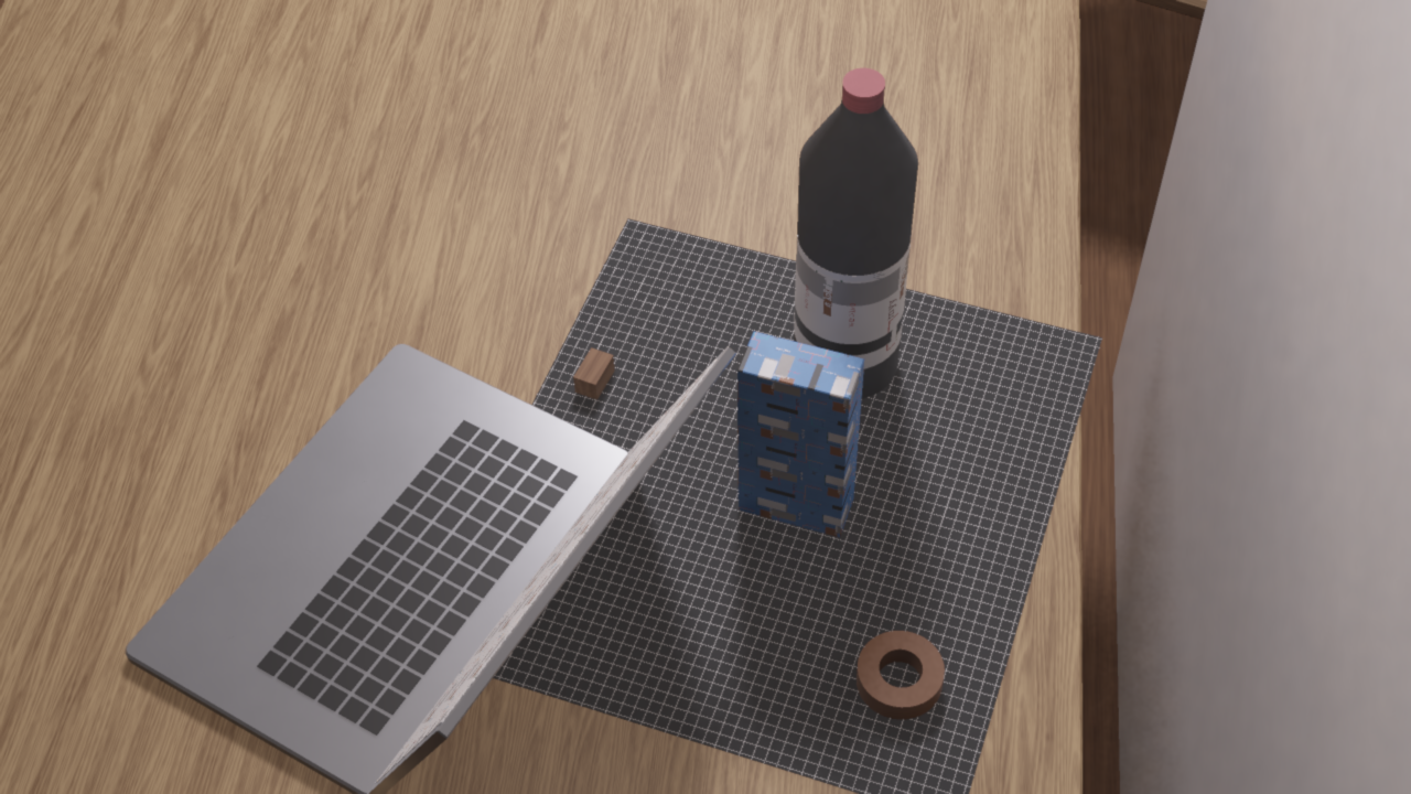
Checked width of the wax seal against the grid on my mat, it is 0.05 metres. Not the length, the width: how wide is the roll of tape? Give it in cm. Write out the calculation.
Distance from the camera ≈ 134.6 cm
Edges: (857, 675), (944, 675)
Size in the image = 944 - 857 = 87 px
Focal length ≈ 1850 px
True size = distance from the camera · size in the image / focal length = 134.6 · 87 / 1850 = 6.3 cm
